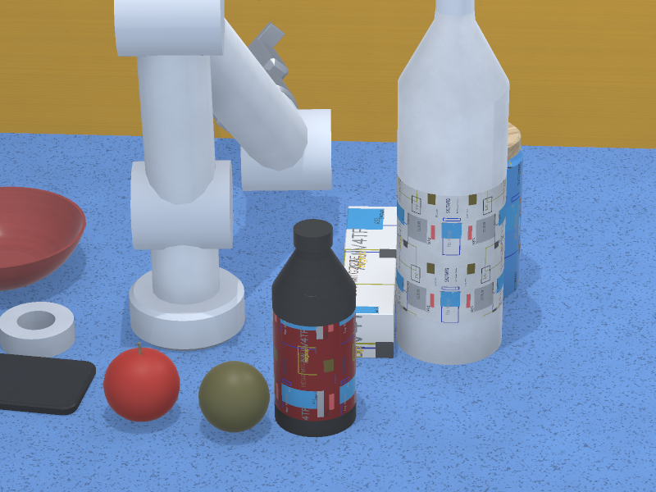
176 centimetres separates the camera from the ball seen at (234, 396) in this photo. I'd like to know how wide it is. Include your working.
Depth = 176.0 cm (given)
Endpoints: (198, 396), (269, 396)
Span in the image = 269 - 198 = 71 px
Focal length: about 2280 px
Actual span = depth * span in the image / focal length = 176.0 * 71 / 2280 = 5.5 cm
